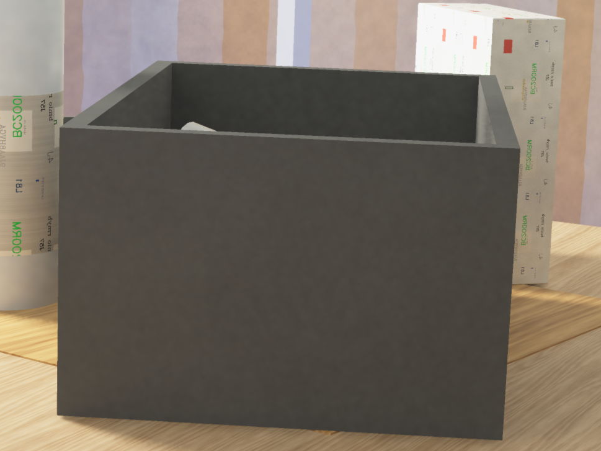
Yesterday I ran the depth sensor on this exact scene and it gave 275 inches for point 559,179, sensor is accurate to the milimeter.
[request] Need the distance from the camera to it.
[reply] 275 inches.
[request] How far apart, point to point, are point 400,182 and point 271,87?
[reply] Approx. 19.1 inches.
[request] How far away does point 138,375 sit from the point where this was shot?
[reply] Approx. 52.7 inches.
